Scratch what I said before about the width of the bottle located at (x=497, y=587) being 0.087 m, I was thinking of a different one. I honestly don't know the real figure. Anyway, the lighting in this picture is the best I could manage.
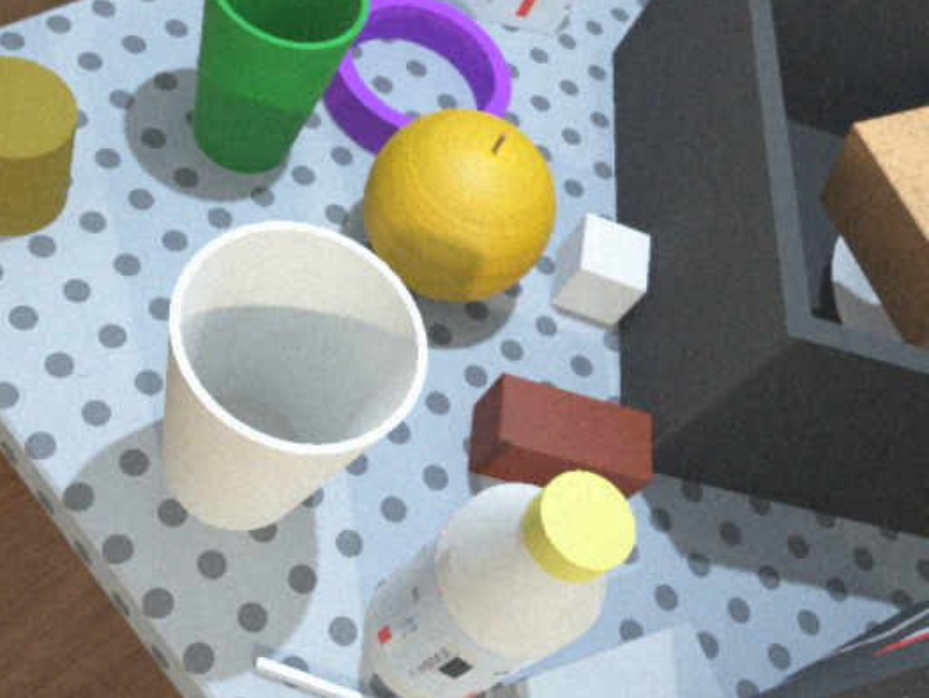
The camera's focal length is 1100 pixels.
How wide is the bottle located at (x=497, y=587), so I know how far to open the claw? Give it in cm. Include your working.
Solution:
Depth ≈ 34.4 cm
Endpoints: (459, 512), (541, 657)
Span in pixels = √((541 − 459)² + (657 − 512)²) = 167 px
True span = depth × span in pixels ÷ focal length = 34.4 × 167 ÷ 1100 = 5.2 cm
